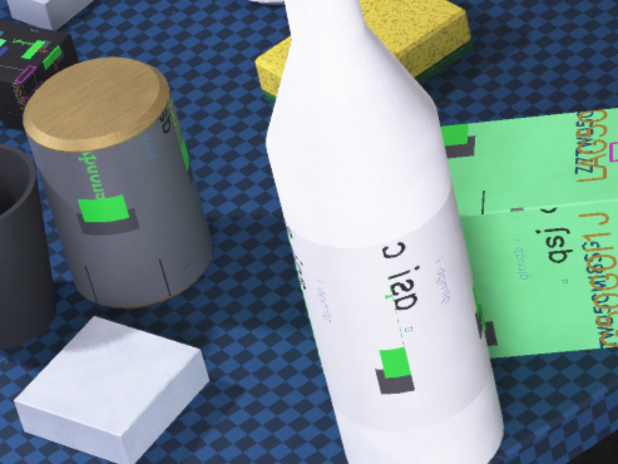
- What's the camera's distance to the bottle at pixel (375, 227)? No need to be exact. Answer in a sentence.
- That's 1.4 metres.
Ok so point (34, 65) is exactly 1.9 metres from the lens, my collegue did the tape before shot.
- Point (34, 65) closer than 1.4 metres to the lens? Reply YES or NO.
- NO
